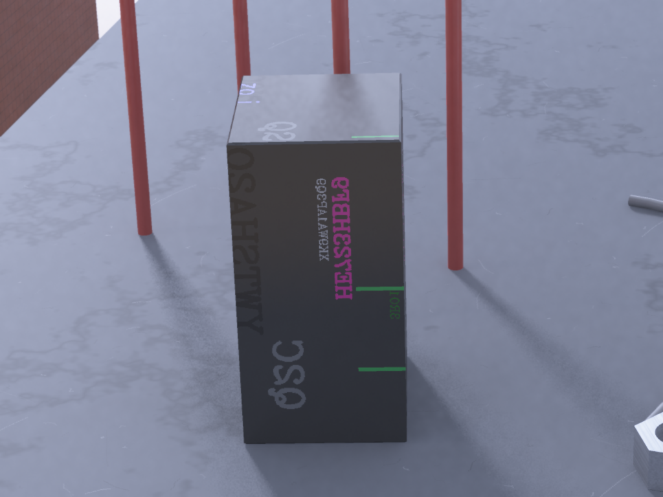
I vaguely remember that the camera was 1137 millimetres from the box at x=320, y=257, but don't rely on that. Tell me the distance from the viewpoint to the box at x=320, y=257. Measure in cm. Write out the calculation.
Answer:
Actual size ≈ 14.6 cm
Edges: (313, 74), (320, 442)
Size in the image = sqrt((320 - 313)^2 + (442 - 74)^2) = 368 px
Focal length ≈ 1990 px
Distance from the camera = focal length * actual size / size in the image = 1990 * 14.6 / 368 = 79.0 cm
